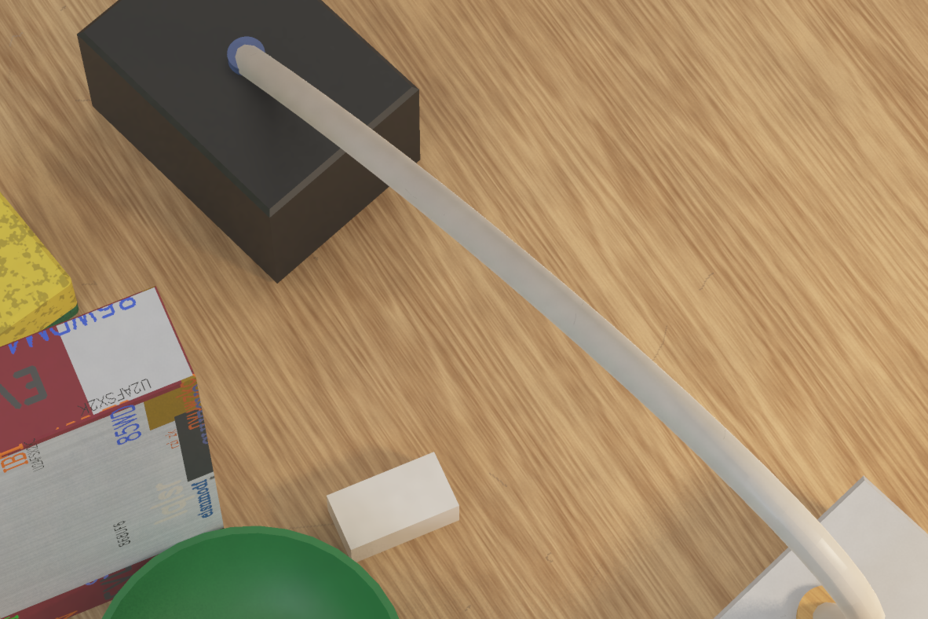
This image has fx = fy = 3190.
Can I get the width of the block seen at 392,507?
2.8 cm

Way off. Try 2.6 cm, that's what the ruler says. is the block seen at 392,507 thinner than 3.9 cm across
yes

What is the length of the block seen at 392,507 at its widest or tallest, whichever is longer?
4.4 cm

